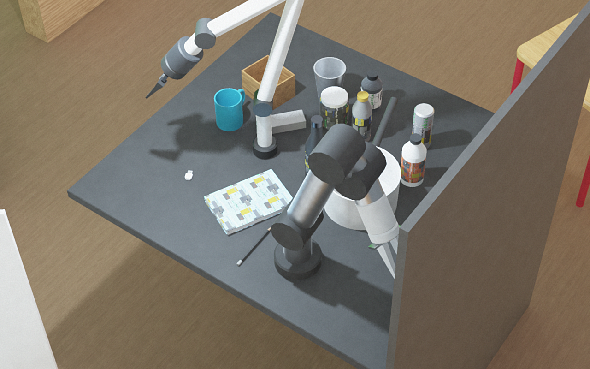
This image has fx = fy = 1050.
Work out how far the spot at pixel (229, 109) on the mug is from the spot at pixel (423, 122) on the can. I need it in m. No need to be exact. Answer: 0.5 m
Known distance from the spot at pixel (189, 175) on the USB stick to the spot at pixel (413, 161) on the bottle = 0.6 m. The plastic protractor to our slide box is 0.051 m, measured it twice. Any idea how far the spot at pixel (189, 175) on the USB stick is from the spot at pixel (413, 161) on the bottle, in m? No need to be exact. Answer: 0.6 m
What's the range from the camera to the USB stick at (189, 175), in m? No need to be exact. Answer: 2.8 m
